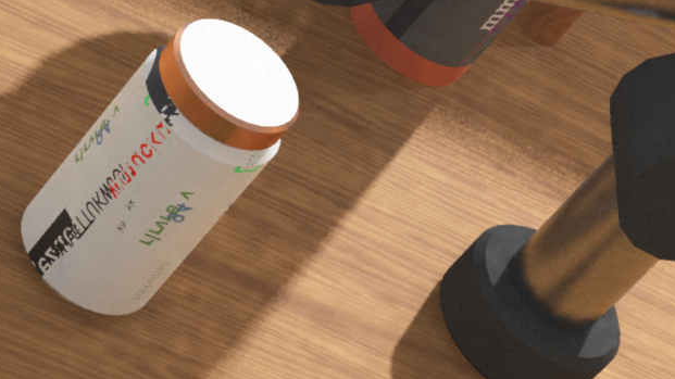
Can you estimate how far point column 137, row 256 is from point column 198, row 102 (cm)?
8.1
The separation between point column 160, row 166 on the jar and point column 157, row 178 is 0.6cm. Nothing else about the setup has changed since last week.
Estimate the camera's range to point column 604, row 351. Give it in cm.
142.1
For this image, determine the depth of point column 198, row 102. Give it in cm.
120.9
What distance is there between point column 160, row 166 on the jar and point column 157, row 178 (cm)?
0.6
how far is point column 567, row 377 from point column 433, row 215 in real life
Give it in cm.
11.7
